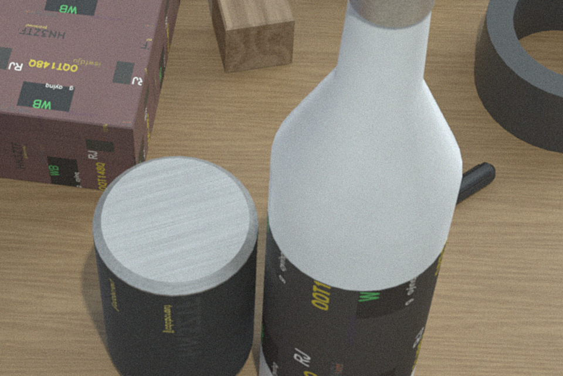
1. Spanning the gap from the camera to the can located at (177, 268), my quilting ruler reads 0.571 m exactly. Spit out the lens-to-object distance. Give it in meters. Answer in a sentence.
The can located at (177, 268) is at a depth of 0.571 m.
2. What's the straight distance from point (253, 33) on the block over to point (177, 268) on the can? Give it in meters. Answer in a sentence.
As the crow flies, point (253, 33) on the block to point (177, 268) on the can is 0.199 m.
